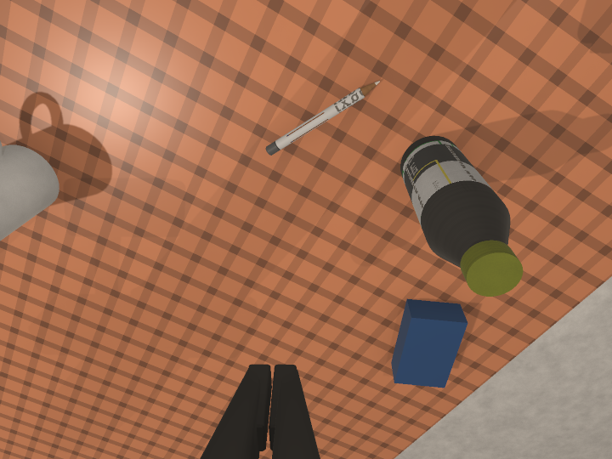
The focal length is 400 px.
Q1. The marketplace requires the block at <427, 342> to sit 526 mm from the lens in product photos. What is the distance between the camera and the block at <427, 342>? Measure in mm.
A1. The camera is separated from the block at <427, 342> by 444 millimeters.

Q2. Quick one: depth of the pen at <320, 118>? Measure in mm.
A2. In camera coordinates, the pen at <320, 118> has a depth of 352 millimeters.

